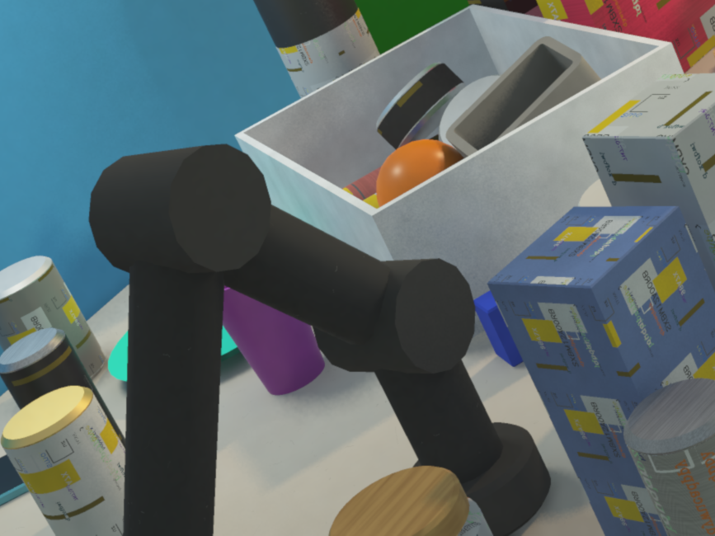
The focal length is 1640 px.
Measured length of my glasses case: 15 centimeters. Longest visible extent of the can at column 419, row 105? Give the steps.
Depth ≈ 142.9 cm
Edges: (386, 141), (453, 73)
Apparent size = sqrt((453 - 386)^2 + (141 - 73)^2) = 95 px
Physical size = depth * apparent size / focal length = 142.9 * 95 / 1640 = 8.3 cm
